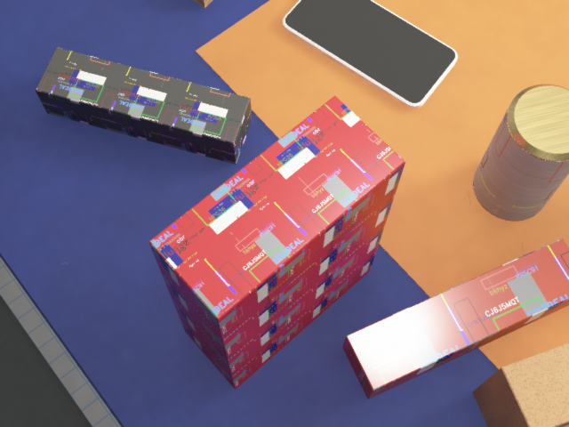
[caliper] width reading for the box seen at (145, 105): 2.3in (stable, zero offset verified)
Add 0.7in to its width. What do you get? 3in
